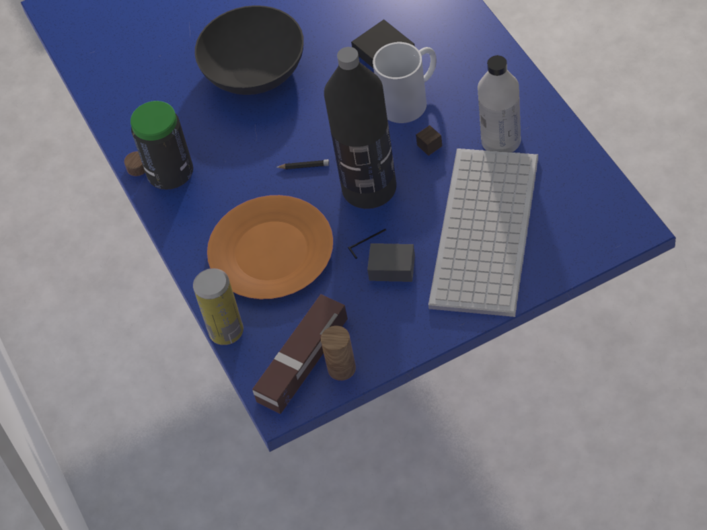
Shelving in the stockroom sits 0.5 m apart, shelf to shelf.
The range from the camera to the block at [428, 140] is 2.6 m.
